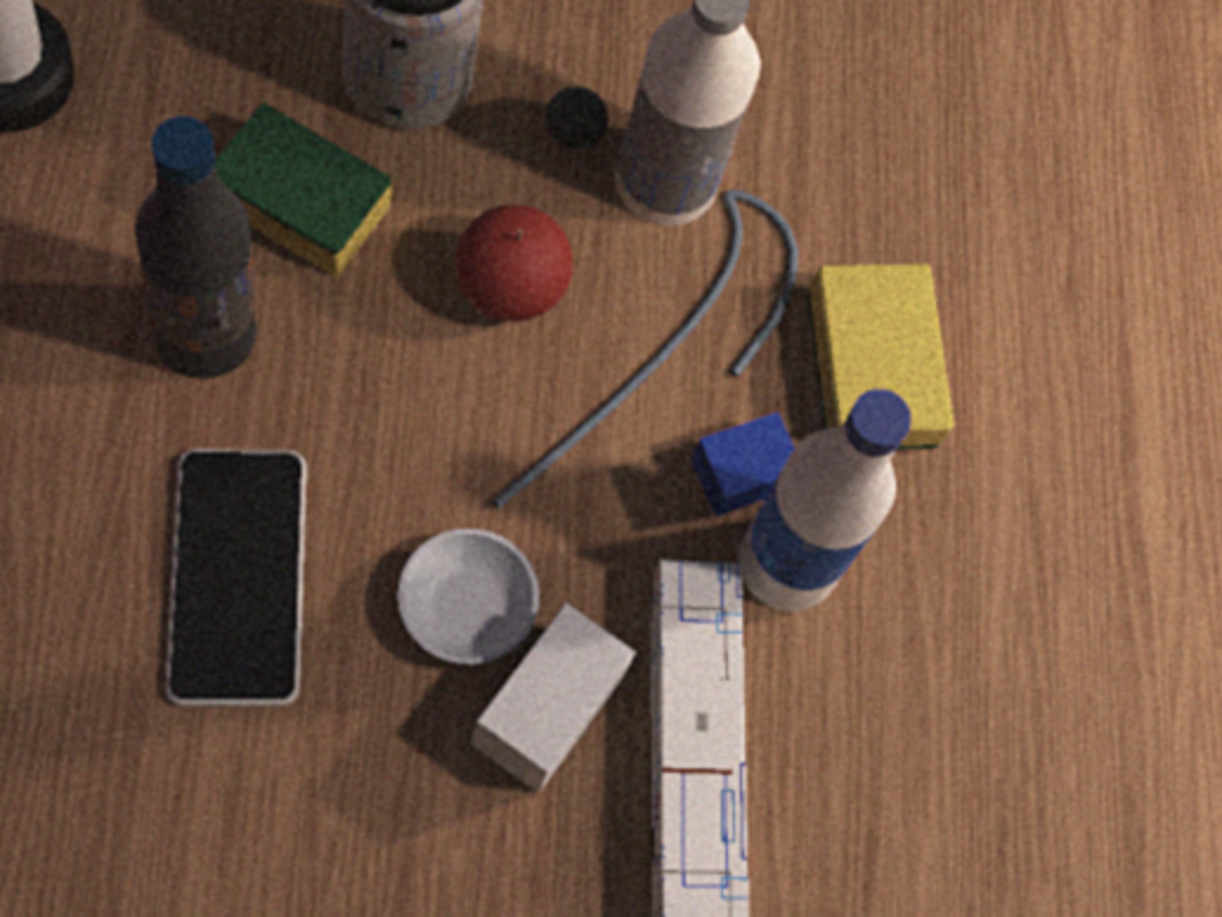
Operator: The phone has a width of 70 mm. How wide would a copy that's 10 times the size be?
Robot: 700 mm.
